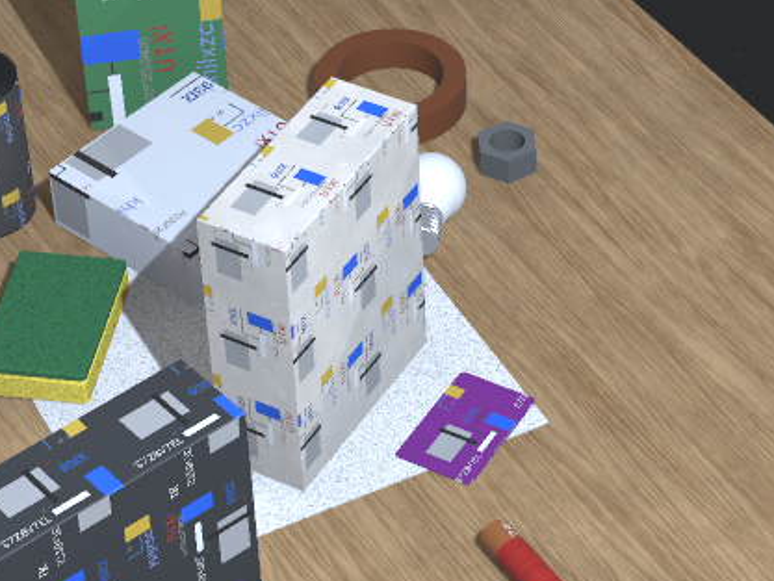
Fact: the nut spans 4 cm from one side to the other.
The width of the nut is 4 cm.
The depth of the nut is 219 cm.
